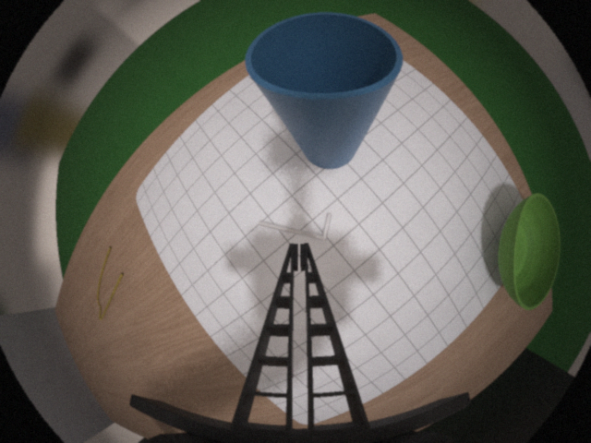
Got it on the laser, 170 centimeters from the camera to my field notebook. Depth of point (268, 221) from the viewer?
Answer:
17.8 centimeters
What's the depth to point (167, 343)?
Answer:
19.4 centimeters
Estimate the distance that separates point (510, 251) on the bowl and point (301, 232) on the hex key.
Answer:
19.3 centimeters
